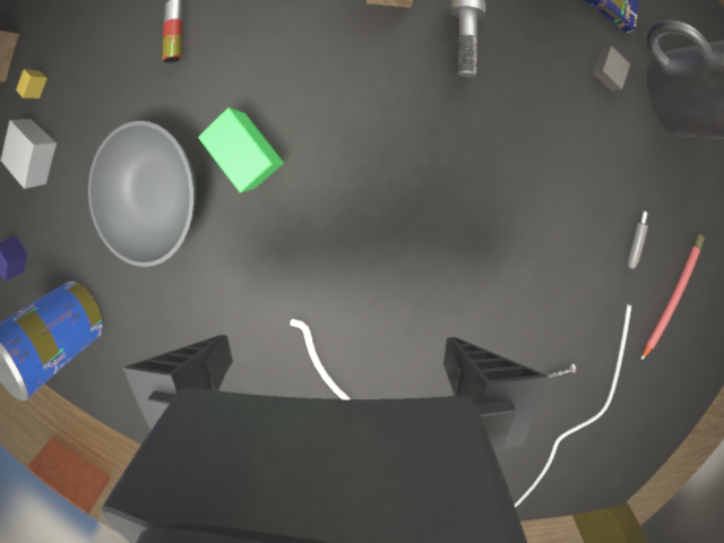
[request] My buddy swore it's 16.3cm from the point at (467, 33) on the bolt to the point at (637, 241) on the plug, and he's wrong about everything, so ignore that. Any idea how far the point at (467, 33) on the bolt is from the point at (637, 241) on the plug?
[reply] 21.2cm
